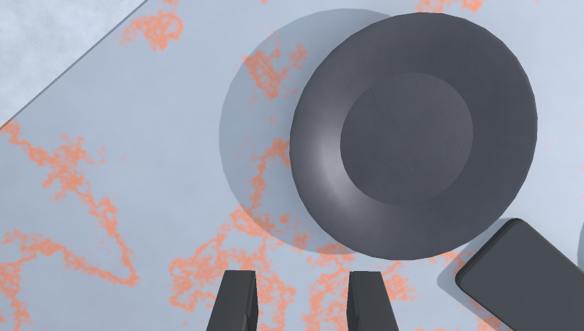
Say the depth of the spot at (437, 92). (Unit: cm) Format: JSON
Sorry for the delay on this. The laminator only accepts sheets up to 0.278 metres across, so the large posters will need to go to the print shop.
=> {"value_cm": 29.5}
